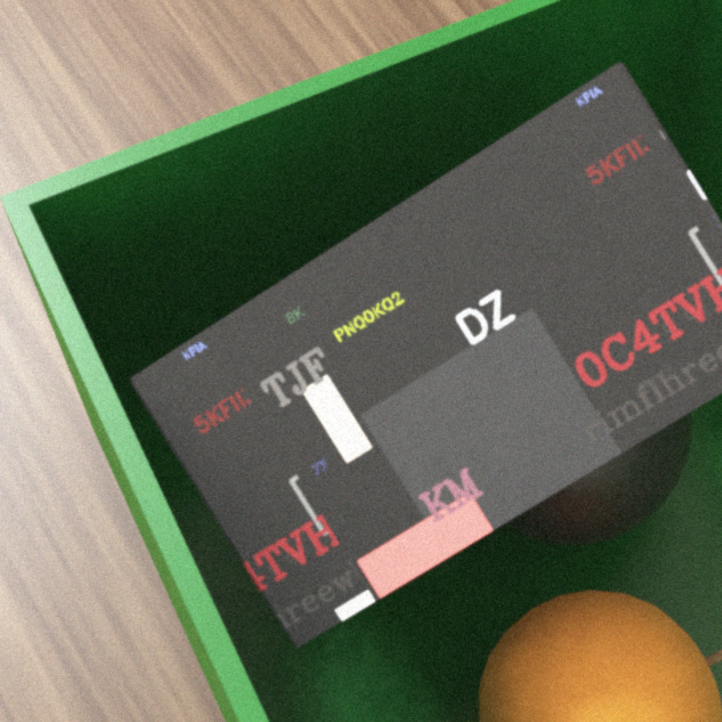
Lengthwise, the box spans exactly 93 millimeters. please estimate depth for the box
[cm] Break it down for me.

Actual size ≈ 9.3 cm (as stated)
Endpoints: (212, 511), (709, 204)
Apparent size = √((709 - 212)² + (511 - 204)²) = 584 px
Focal length ≈ 1500 px
Distance from the camera = focal length · actual size / apparent size = 1500 · 9.3 / 584 = 23.9 cm
